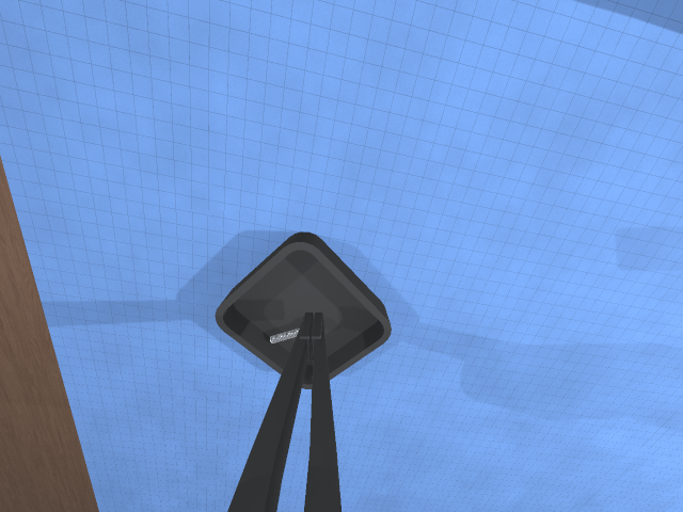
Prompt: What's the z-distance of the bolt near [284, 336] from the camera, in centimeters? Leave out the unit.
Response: 19

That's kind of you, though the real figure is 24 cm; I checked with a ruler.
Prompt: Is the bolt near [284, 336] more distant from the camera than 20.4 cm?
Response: Yes

